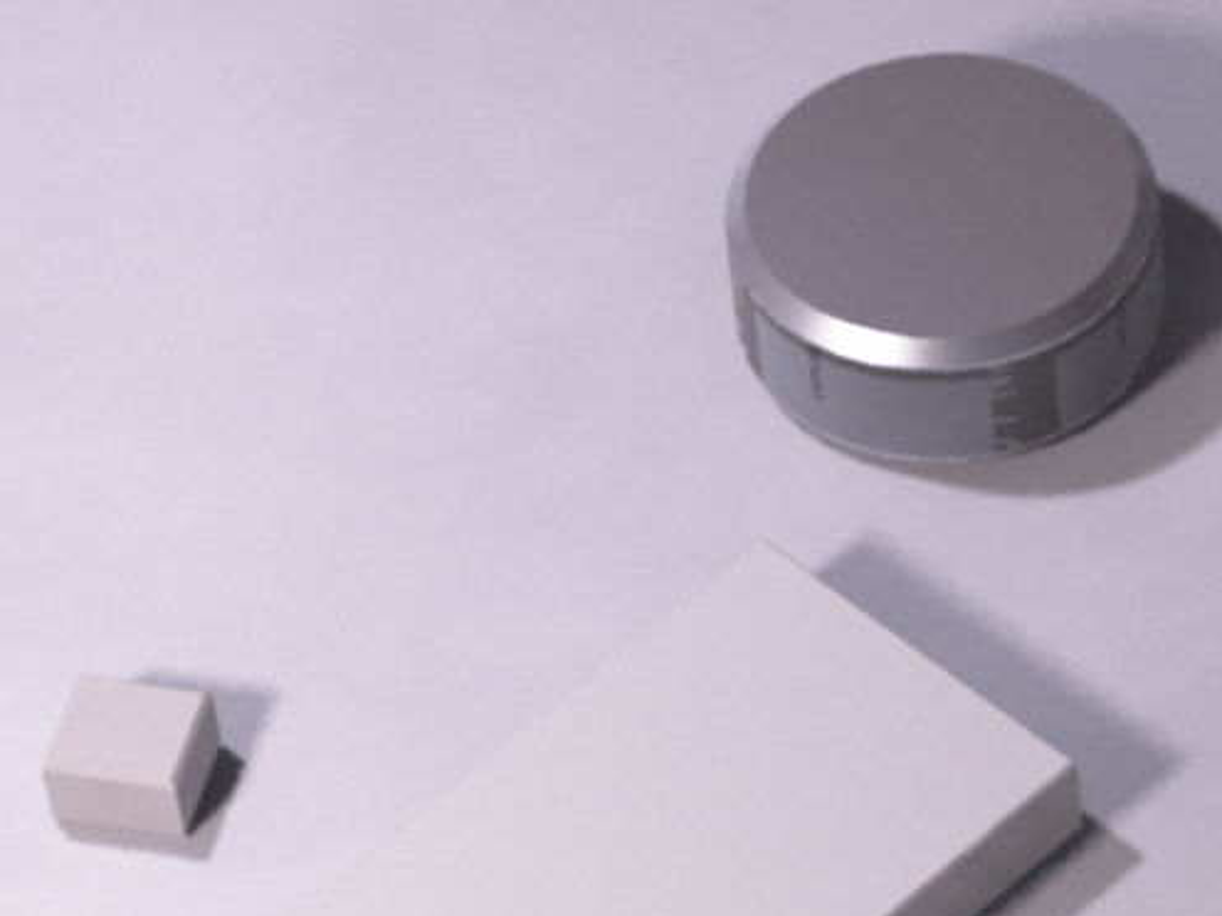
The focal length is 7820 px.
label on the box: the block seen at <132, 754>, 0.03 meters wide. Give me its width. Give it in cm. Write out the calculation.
Real span = 3.0 cm (from the question)
Answer: 3.0 cm
